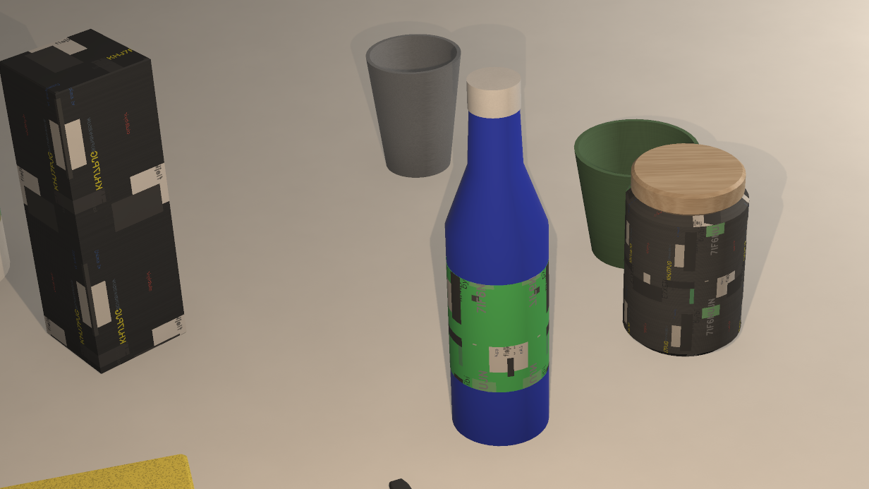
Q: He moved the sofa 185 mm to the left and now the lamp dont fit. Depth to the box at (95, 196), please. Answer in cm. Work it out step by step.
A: True size: about 21.6 cm
Opposite edges: (69, 36), (128, 359)
Apparent size = sqrt((128 - 69)^2 + (359 - 36)^2) = 328 px
Focal length: about 1680 px
Depth = focal length * true size / apparent size = 1680 * 21.6 / 328 = 110.6 cm
